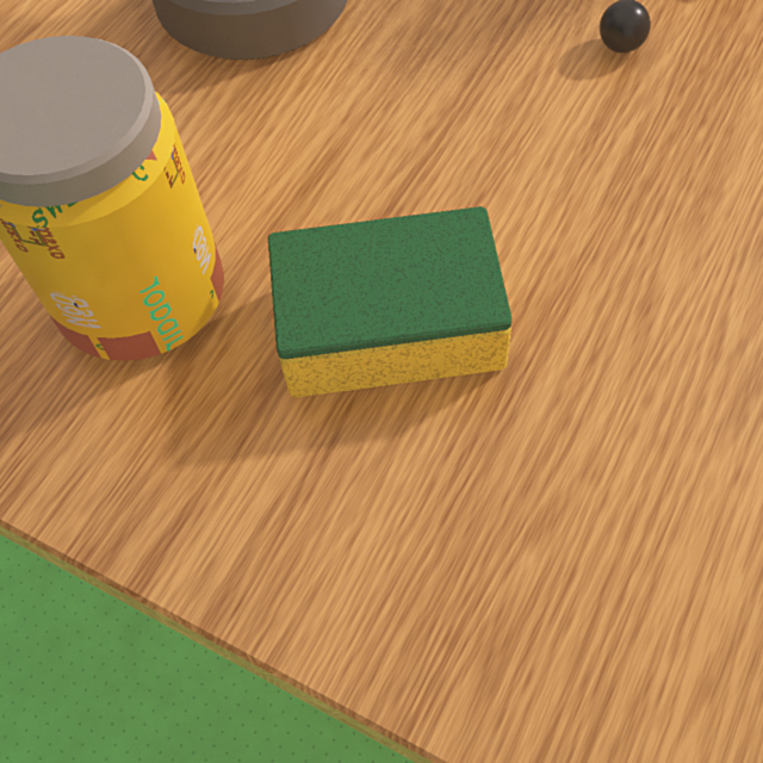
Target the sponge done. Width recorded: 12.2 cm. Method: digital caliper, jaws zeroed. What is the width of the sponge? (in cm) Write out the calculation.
Actual span ≈ 12.2 cm (as stated)
So the width is 12.2 cm.
